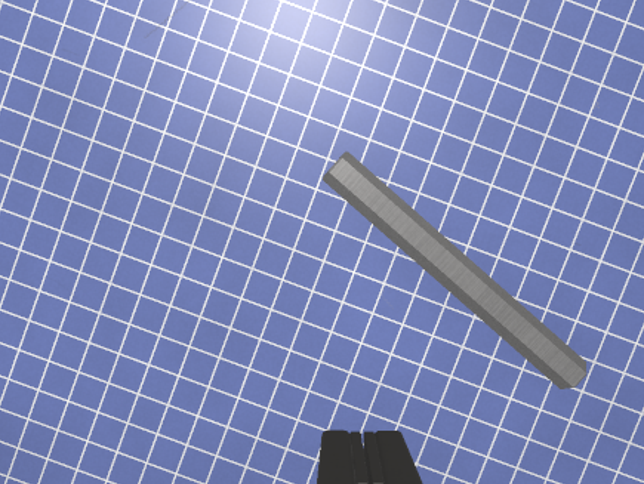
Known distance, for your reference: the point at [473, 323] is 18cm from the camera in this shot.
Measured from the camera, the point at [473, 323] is 18cm away.
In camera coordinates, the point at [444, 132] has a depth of 17.5cm.
